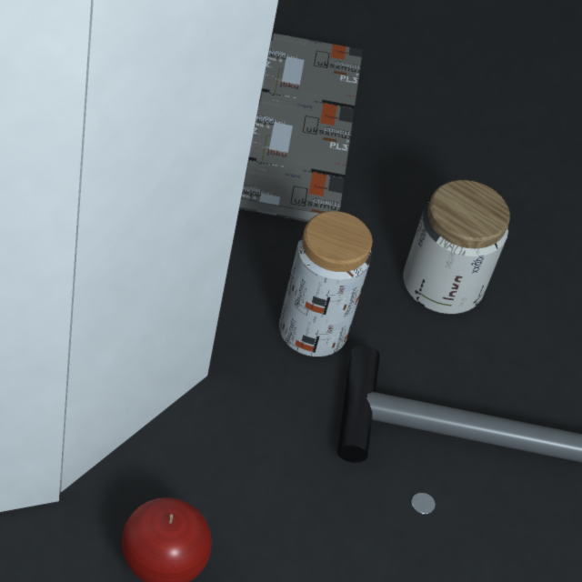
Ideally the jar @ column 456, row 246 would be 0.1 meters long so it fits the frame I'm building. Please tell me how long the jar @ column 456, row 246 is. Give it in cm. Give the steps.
Depth ≈ 144.4 cm
Opposite edges: (436, 310), (478, 183)
Size in pixels = √((478 - 436)² + (310 - 183)²) = 134 px
Focal length ≈ 1550 px
Real size = depth × size in pixels / focal length = 144.4 × 134 / 1550 = 12.5 cm
